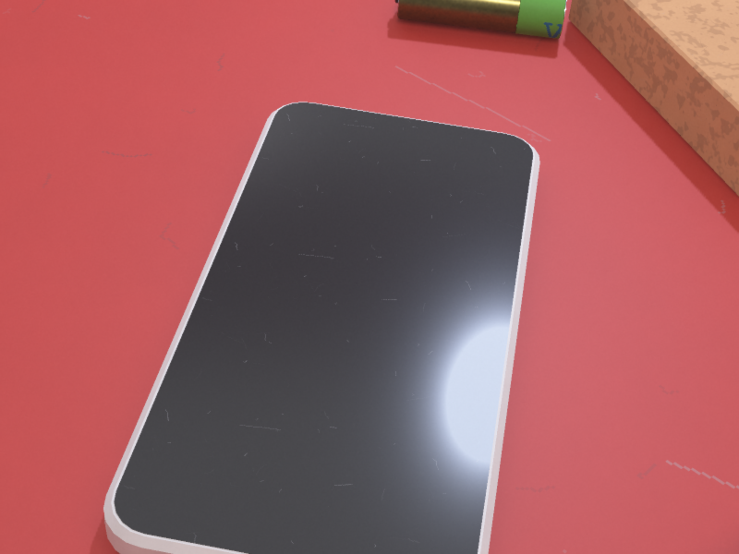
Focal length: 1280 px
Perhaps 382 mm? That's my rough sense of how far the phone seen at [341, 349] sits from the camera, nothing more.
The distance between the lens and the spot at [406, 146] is 331 mm.
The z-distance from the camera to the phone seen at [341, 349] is 274 mm.
